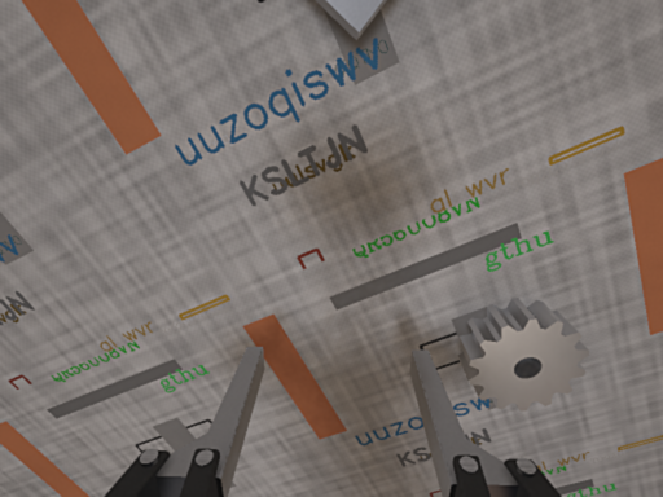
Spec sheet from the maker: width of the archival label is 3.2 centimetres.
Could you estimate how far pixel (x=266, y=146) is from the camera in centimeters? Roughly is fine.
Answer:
16
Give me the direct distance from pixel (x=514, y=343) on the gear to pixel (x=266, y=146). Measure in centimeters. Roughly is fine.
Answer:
15
